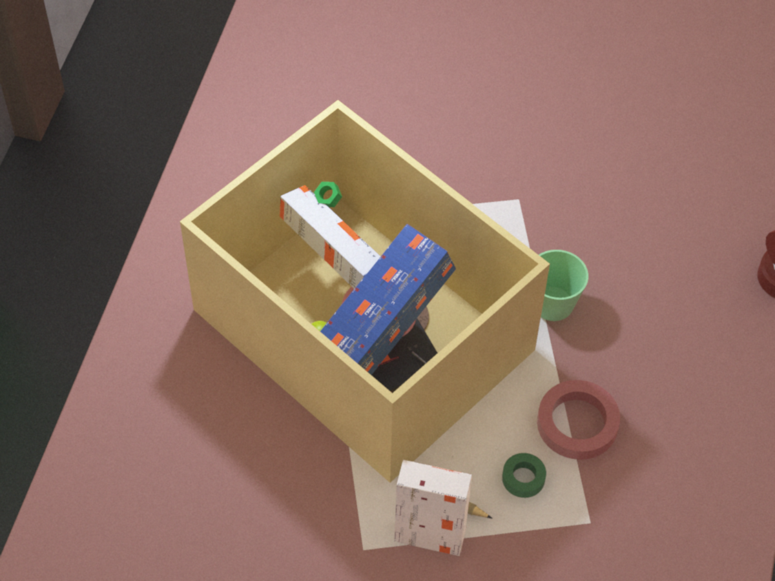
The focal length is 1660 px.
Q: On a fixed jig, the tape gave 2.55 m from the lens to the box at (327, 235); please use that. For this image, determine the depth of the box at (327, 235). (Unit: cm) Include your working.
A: Depth ~ 255.0 cm (from the question)
There's nothing to calculate: the depth is 255.0 cm.
